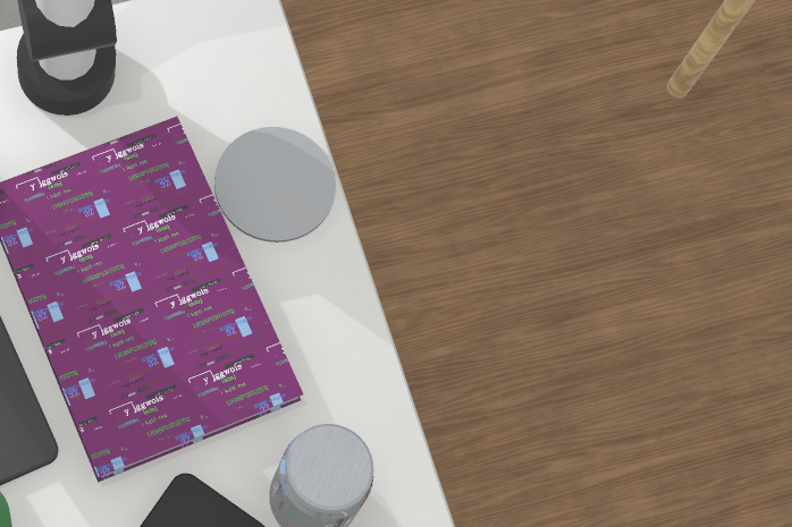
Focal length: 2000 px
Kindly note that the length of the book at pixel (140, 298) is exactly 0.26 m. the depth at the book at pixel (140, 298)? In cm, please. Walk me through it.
True span = 26.0 cm (as stated)
Edges: (84, 151), (201, 440)
Apparent span = √((201 - 84)² + (440 - 151)²) = 312 px
Depth = focal length · true span / apparent span = 2000 · 26.0 / 312 = 166.7 cm
